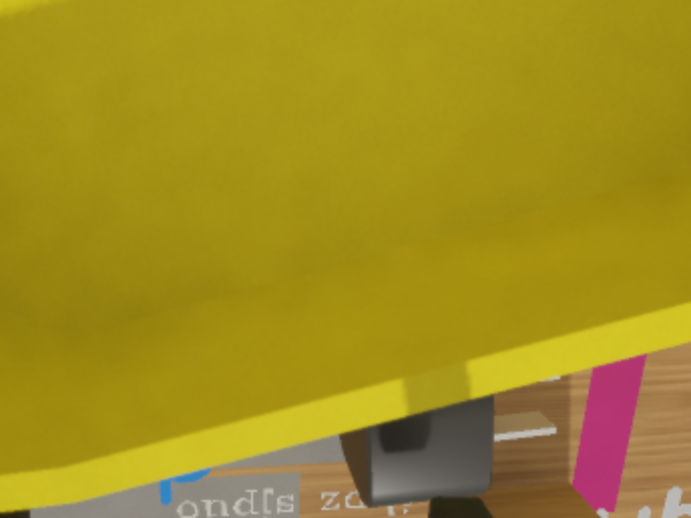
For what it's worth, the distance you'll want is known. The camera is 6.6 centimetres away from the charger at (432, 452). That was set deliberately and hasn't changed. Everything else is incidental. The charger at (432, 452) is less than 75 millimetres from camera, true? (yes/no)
Yes
